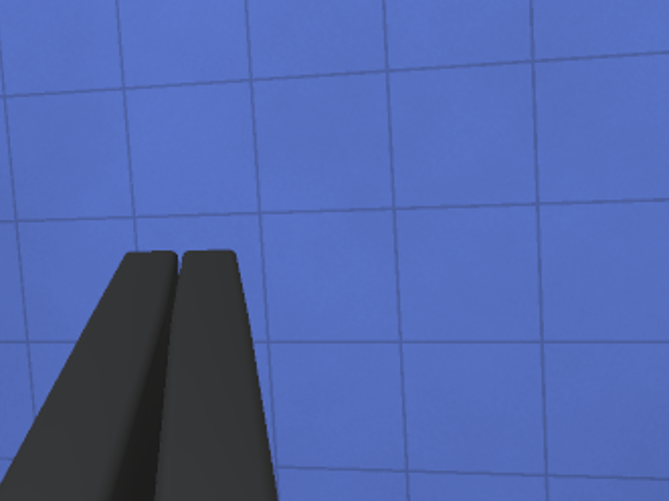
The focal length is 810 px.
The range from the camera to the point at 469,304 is 161 mm.
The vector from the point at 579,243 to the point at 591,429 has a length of 36 mm.
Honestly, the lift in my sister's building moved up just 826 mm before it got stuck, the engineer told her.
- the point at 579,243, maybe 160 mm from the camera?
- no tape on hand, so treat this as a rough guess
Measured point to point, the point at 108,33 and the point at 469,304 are 90 mm apart.
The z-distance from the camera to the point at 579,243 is 156 mm.
